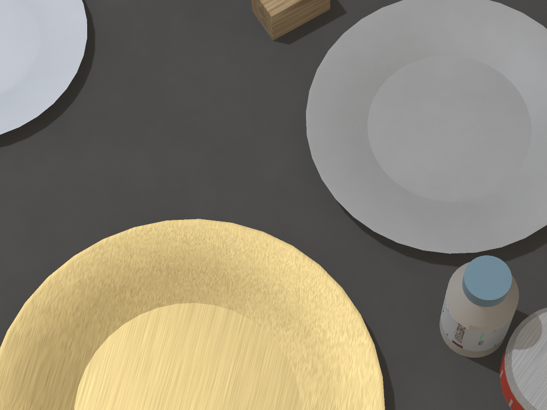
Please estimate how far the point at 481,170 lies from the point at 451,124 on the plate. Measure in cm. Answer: 4.2
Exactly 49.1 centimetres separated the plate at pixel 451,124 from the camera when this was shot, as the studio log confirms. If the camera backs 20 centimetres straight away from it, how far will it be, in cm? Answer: 69.1
